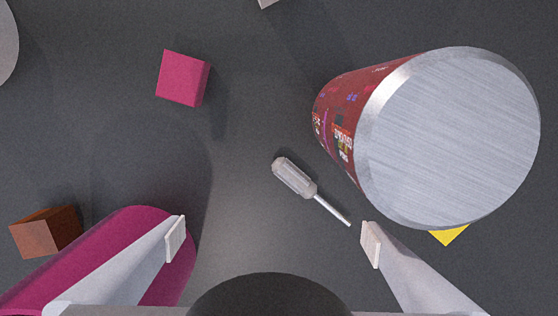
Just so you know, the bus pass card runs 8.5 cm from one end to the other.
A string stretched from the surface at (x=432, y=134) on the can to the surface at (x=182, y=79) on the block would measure 16 cm.
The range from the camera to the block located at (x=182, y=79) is 19 cm.
